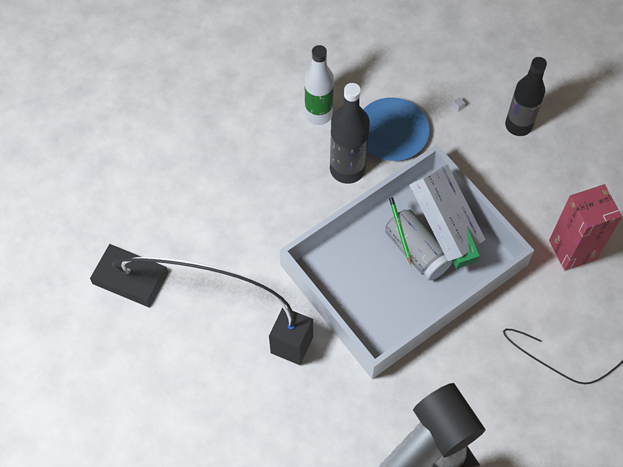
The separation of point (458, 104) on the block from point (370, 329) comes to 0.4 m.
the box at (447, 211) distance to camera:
1.53 m
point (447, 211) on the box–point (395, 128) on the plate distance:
0.22 m
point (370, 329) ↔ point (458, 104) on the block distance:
0.4 m
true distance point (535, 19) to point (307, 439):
0.8 m
